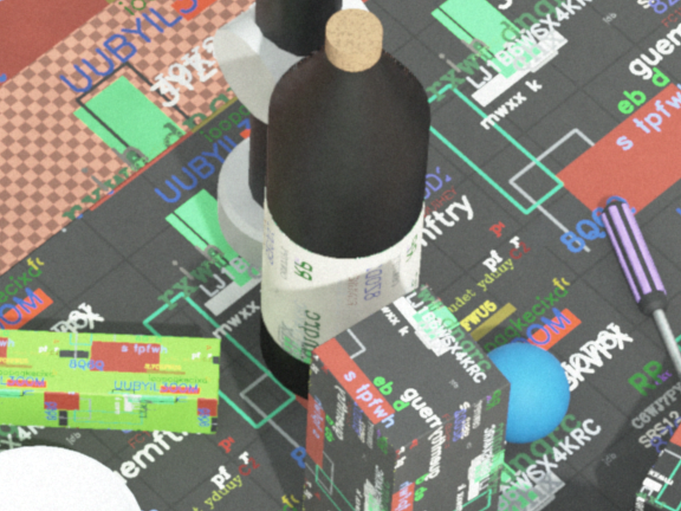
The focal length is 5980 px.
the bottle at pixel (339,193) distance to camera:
3.22 metres
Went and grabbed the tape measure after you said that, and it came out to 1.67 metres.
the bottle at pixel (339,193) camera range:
1.67 metres
